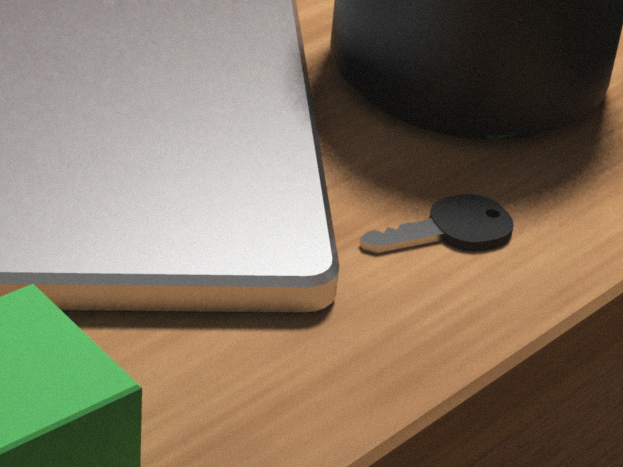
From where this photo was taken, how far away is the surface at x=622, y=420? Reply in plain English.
Maybe 144.6 centimeters.
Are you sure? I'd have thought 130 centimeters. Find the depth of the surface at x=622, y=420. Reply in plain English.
About 144.6 centimeters from the camera.
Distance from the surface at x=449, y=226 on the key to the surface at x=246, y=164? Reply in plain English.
I'd say 5.8 centimeters.
